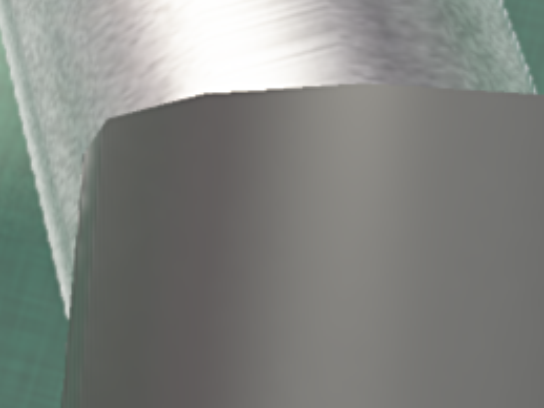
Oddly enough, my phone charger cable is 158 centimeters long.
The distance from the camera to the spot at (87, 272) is 29 centimeters.
